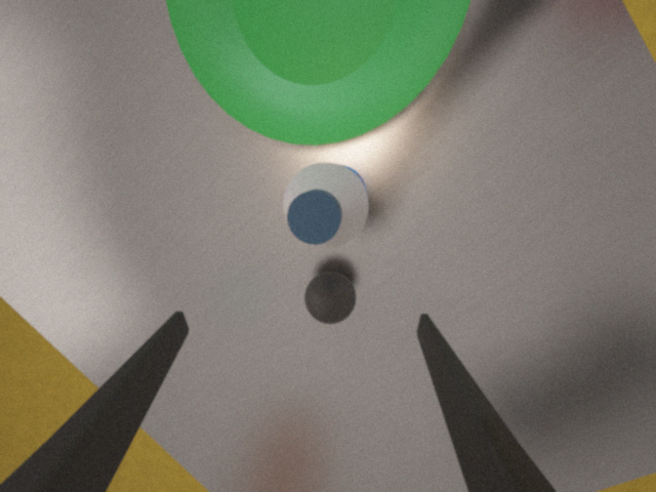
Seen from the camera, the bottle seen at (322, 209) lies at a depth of 14.5 centimetres.
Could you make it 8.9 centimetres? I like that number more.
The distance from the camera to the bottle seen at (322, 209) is 14.5 centimetres.
